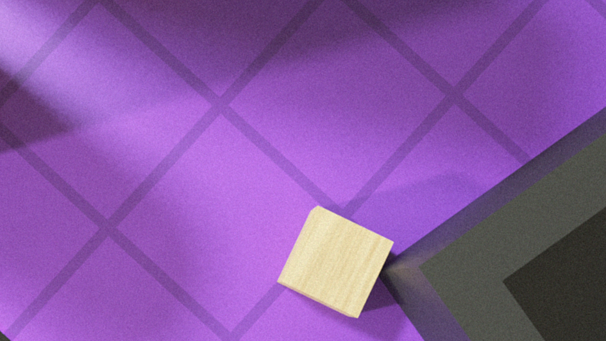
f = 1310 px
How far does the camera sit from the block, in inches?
about 13.8 inches

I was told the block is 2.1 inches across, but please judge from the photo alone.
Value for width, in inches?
about 0.9 inches

